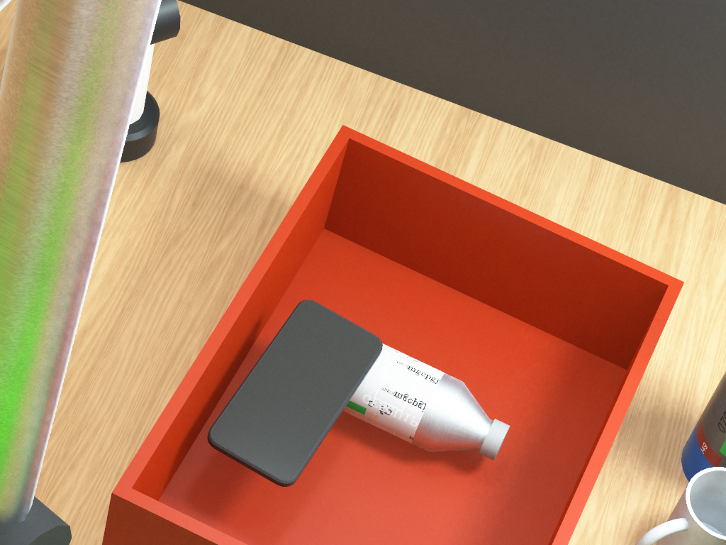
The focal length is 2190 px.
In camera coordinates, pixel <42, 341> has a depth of 120 cm.
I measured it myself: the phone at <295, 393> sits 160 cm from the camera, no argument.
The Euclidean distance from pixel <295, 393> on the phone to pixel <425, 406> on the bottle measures 10 cm.
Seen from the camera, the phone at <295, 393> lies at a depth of 160 cm.
